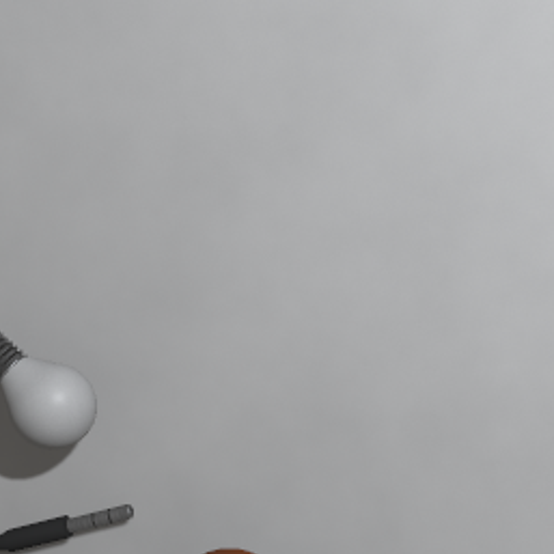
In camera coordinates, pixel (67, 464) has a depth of 381 millimeters.
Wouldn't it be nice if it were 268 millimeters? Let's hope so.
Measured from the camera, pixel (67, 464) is 381 millimeters away.
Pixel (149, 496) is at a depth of 377 millimeters.
